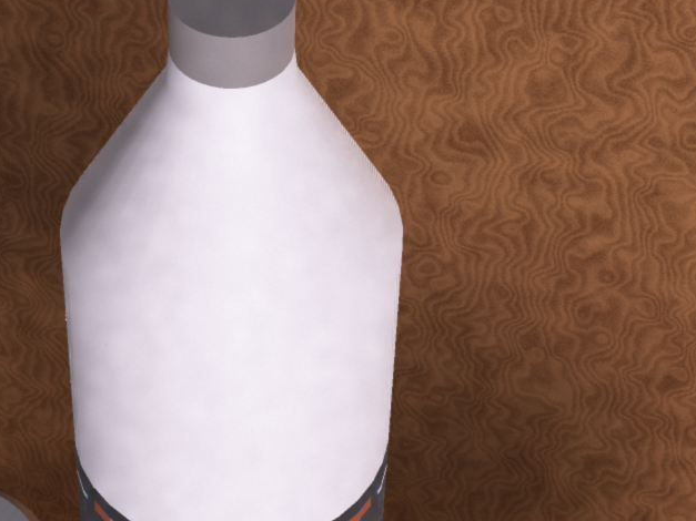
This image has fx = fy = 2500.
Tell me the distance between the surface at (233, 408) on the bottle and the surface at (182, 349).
about 2.4 cm
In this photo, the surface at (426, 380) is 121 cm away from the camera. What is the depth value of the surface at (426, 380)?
121 cm
